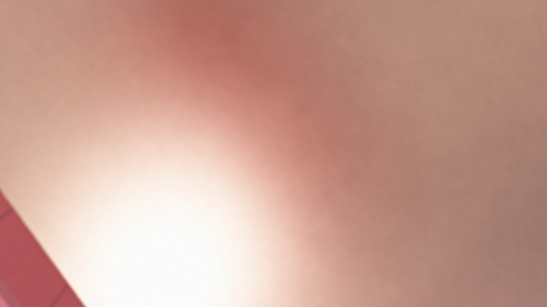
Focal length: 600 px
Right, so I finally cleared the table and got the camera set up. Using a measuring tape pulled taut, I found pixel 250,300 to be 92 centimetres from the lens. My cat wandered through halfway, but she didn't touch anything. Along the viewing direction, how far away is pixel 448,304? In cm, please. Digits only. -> 90.9
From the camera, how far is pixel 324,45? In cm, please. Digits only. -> 80.8
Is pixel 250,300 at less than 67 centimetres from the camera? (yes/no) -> No
